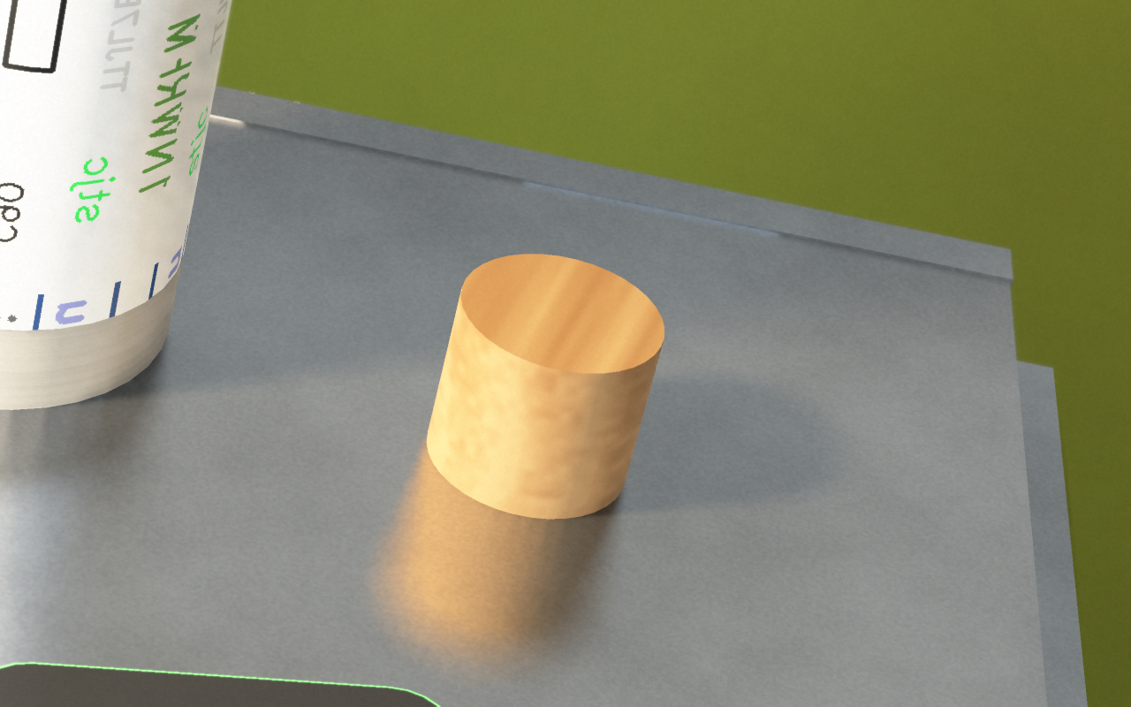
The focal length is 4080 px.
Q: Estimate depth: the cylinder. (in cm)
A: 61.8 cm
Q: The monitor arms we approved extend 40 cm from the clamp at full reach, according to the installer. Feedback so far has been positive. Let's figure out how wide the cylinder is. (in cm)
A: 3.2 cm
